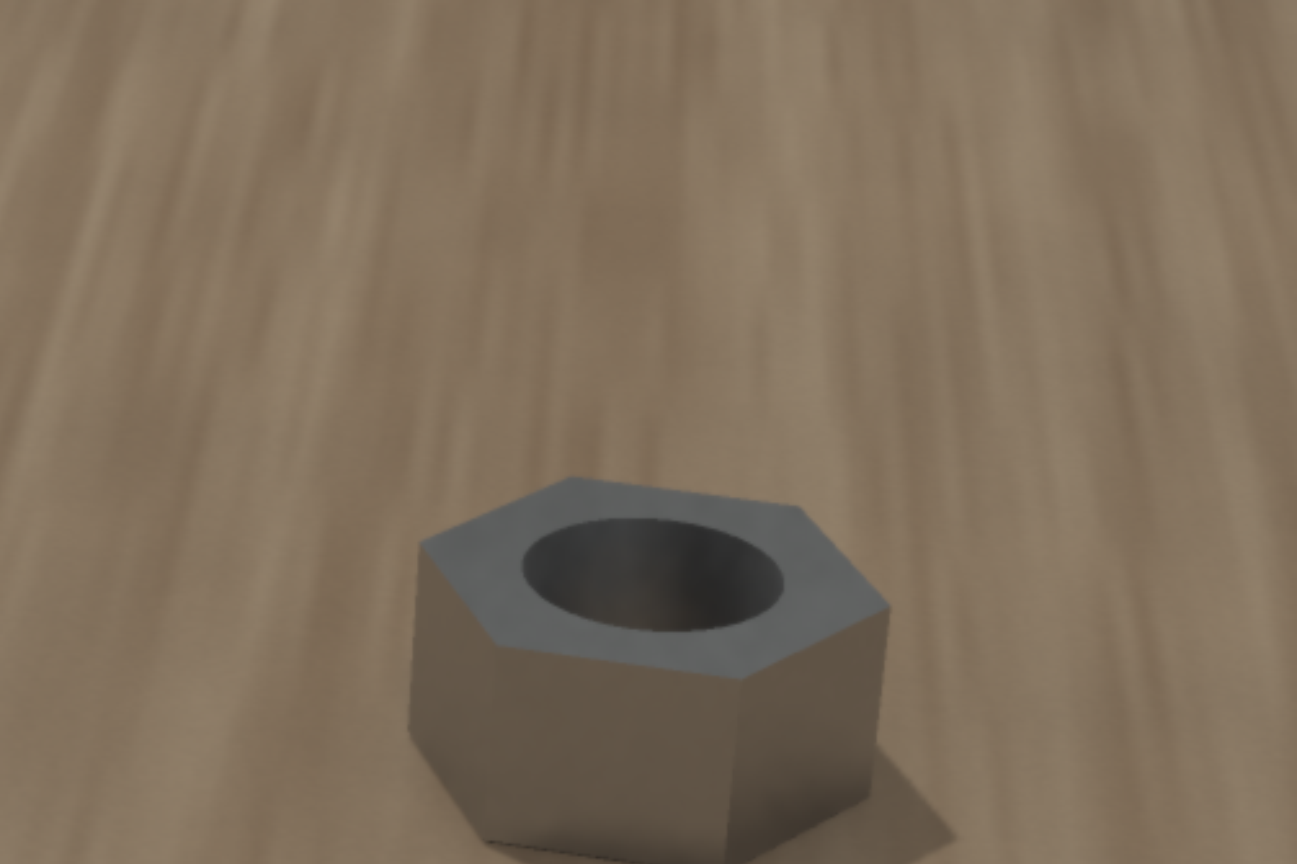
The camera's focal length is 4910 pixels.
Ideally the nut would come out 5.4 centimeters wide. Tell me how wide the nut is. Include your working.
Depth ≈ 30.5 cm
Opposite edges: (413, 645), (878, 706)
Size in pixels = √((878 - 413)² + (706 - 645)²) = 469 px
True size = depth × size in pixels / focal length = 30.5 × 469 / 4910 = 2.9 cm
